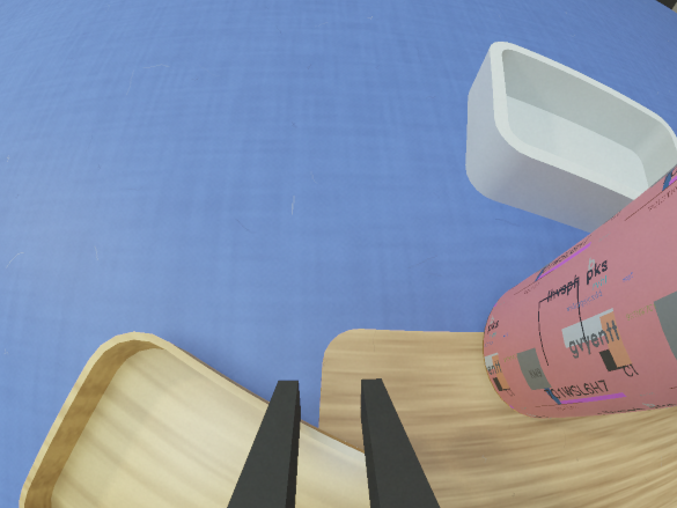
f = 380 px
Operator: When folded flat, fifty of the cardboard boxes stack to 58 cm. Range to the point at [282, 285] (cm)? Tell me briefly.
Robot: Roughly 13.2 cm from the viewpoint.
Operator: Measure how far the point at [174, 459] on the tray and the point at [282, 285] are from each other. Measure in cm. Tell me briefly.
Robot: approx 7.2 cm
